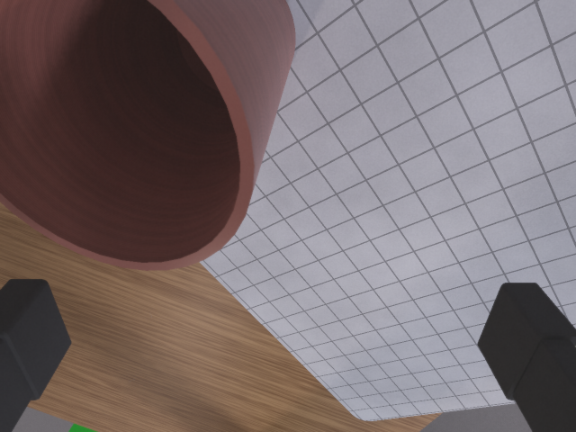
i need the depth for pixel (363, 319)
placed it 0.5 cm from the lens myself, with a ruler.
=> Roughly 25.4 cm. The 0.5 cm figure must have the wrong number or unit.
